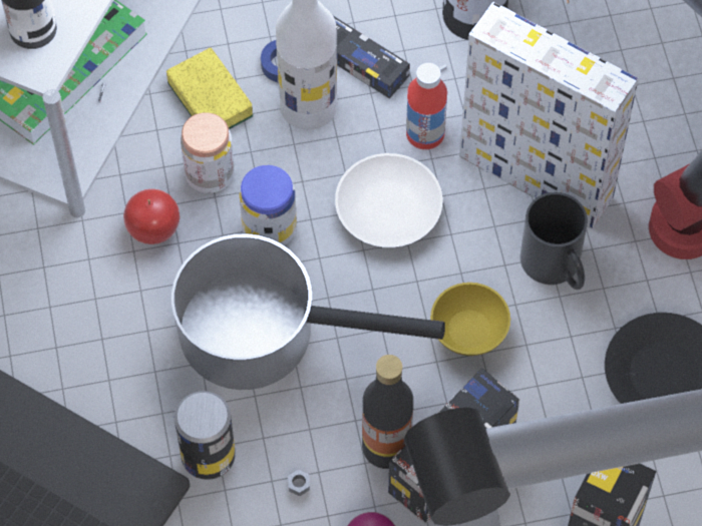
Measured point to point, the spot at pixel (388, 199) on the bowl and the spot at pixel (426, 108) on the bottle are 0.13 m apart.
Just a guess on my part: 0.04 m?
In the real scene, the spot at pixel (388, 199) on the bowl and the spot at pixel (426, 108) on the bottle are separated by 0.13 m, point to point.
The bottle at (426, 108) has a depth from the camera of 2.79 m.
